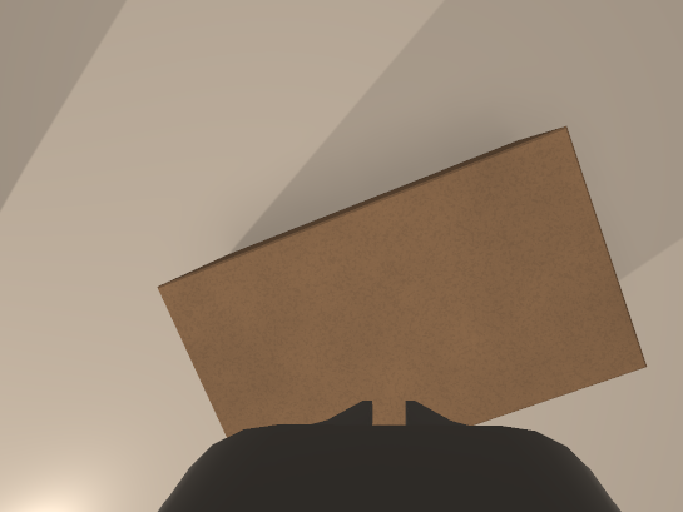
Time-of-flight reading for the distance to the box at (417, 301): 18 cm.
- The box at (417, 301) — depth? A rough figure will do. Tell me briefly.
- Using the given value, 18 cm.
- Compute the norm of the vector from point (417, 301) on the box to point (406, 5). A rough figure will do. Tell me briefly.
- Straight line: 15 cm.
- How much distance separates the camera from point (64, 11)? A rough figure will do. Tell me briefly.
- It's 26 cm away.
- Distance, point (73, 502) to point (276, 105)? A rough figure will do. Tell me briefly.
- I get 25 cm.
